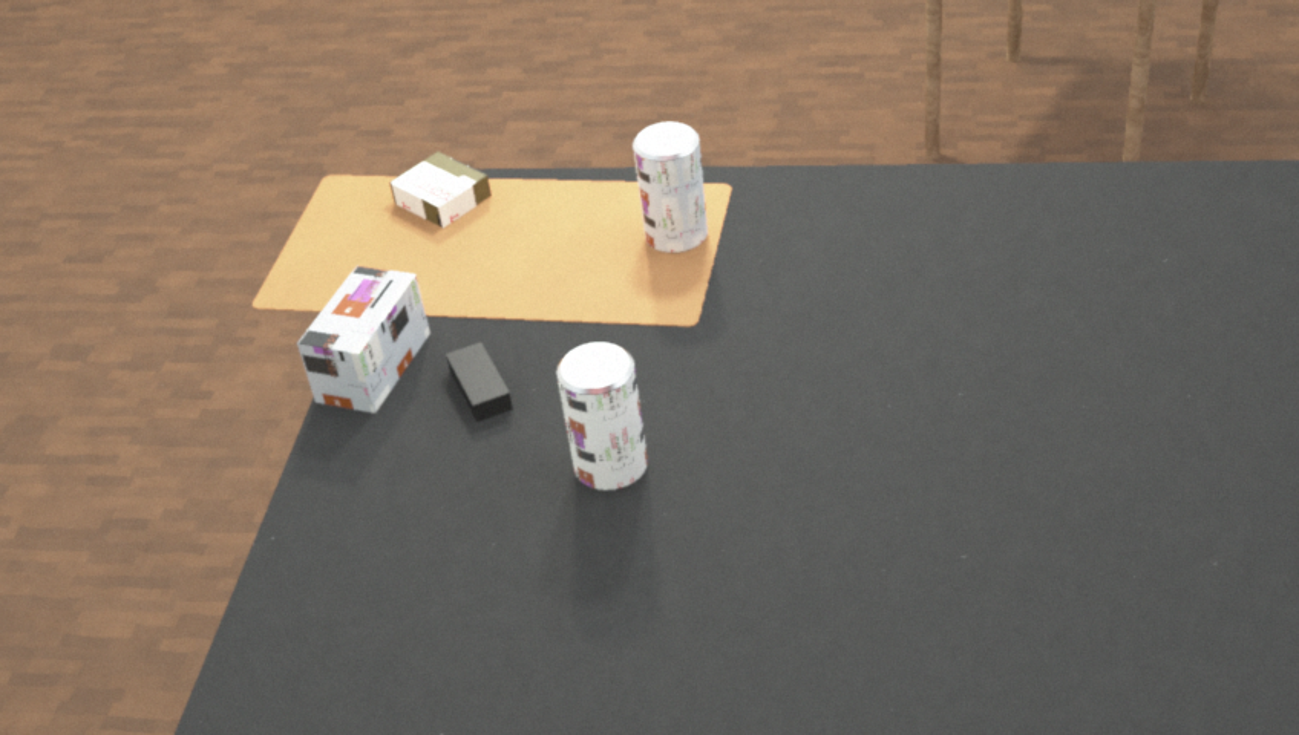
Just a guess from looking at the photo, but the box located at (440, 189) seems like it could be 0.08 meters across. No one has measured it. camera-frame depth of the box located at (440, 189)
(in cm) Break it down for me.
Real span ≈ 8.2 cm
Edges: (409, 209), (472, 168)
Span in the image = sqrt((472 - 409)^2 + (209 - 168)^2) = 75 px
Focal length ≈ 1670 px
Distance = focal length * real span / span in the image = 1670 * 8.2 / 75 = 182.6 cm
